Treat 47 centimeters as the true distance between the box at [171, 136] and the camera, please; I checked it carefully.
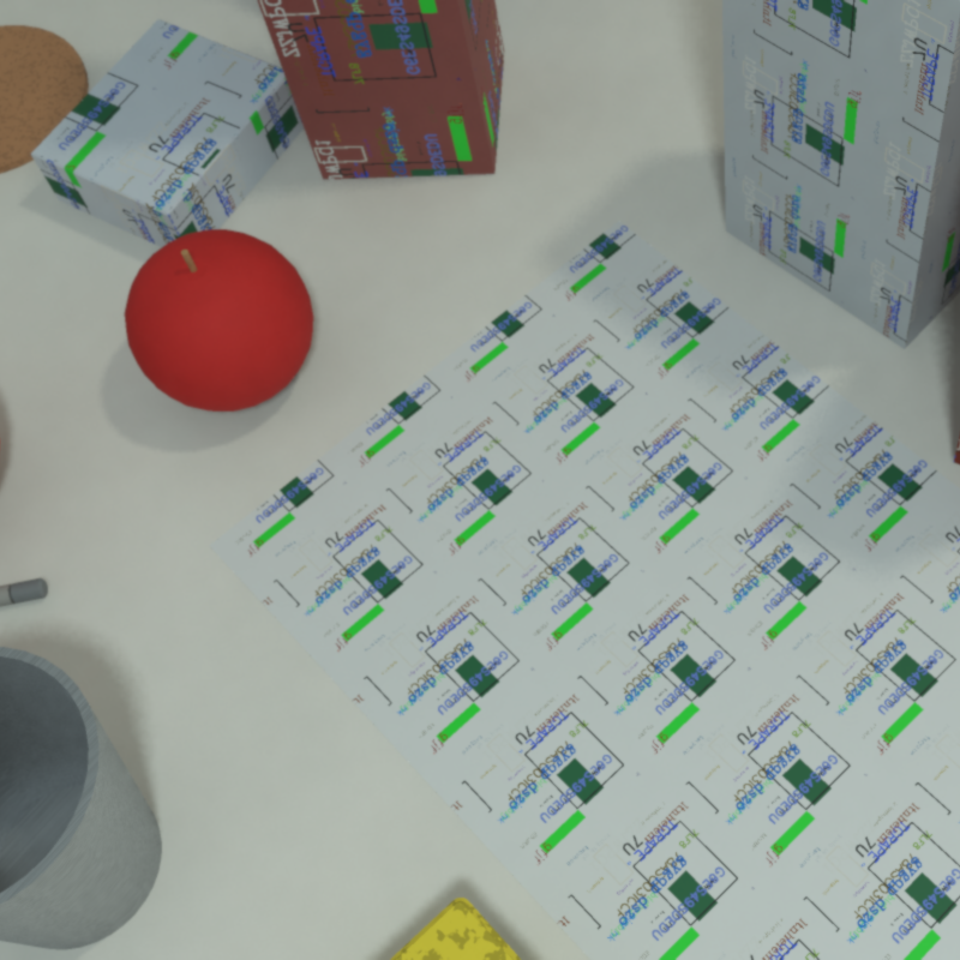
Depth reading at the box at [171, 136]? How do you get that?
Depth = 47.0 cm (your figure)
Answer: 47.0 cm
